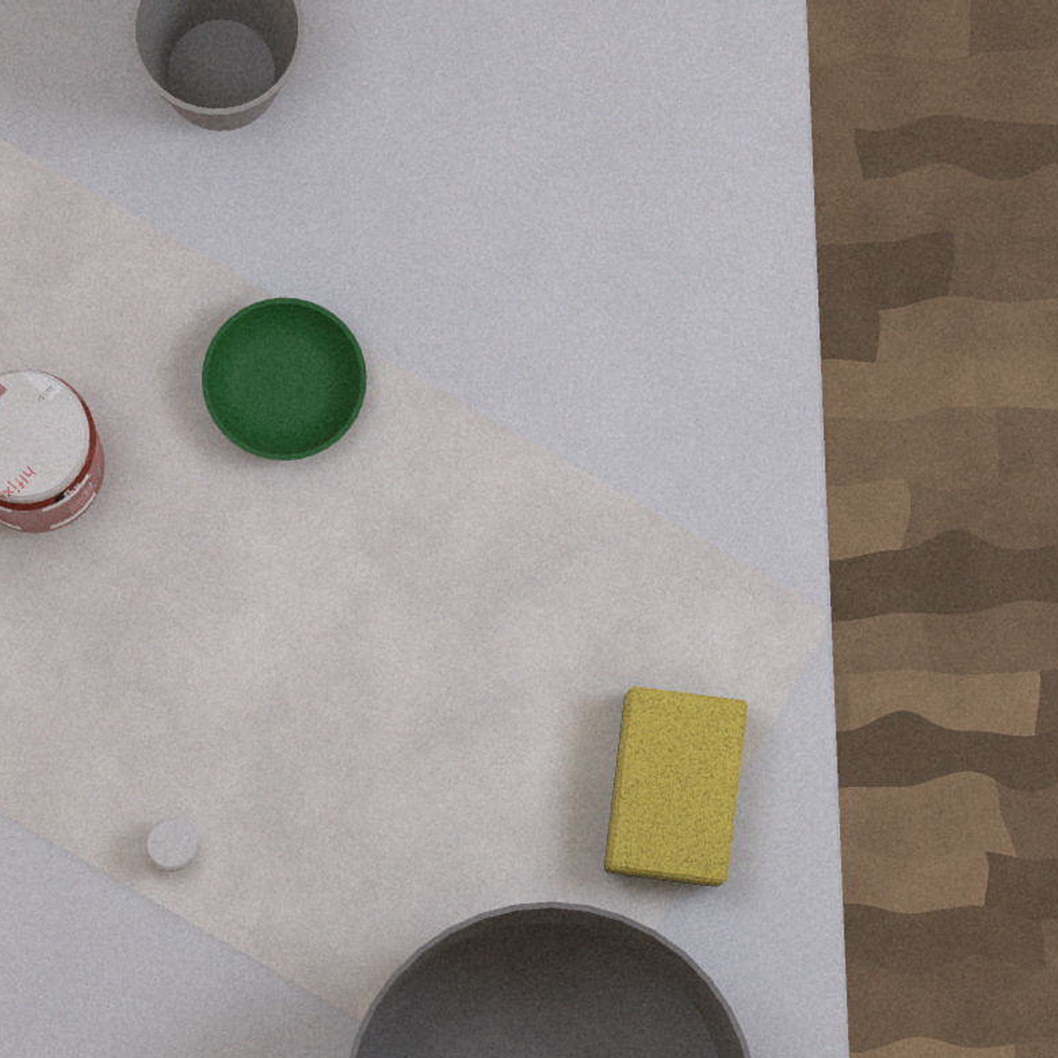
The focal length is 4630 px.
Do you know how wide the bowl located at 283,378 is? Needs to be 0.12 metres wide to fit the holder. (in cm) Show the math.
Distance from the camera ≈ 236.4 cm
Opposite edges: (202, 379), (366, 379)
Apparent span = 366 - 202 = 164 px
True span = distance from the camera * apparent span / focal length = 236.4 * 164 / 4630 = 8.4 cm
